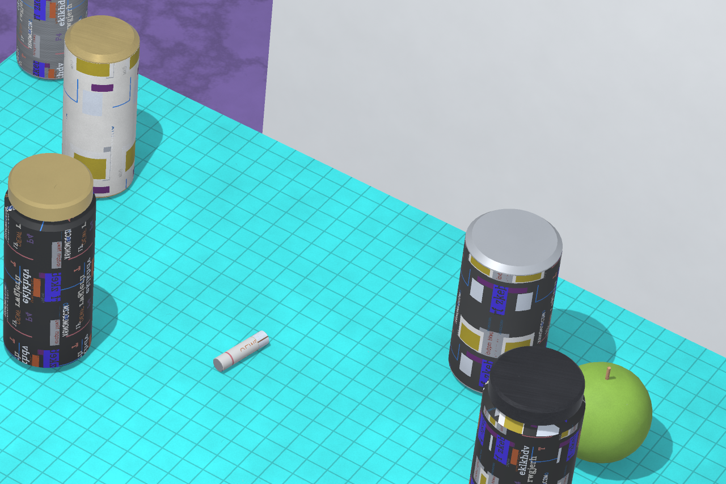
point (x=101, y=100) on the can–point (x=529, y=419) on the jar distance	44 centimeters
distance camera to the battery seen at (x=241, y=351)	218 centimeters
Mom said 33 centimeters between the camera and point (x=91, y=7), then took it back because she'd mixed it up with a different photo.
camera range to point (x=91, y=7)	382 centimeters
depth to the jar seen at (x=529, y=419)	197 centimeters
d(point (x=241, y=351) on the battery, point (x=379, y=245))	16 centimeters
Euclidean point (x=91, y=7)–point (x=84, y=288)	173 centimeters
